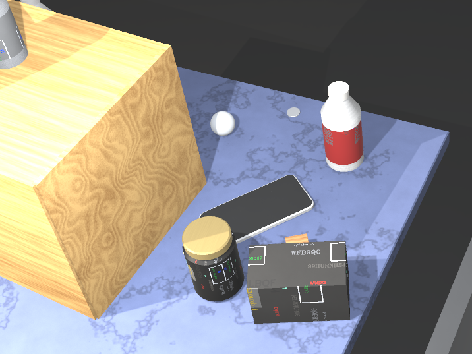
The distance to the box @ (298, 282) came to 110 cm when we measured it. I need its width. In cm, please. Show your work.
Distance ≈ 110.0 cm (from the question)
Edge pixels: (246, 284), (349, 280)
Size in the image = √((349 - 246)² + (284 - 280)²) = 103 px
Focal length ≈ 880 px
True size = distance · size in the image / focal length = 110.0 · 103 / 880 = 12.9 cm
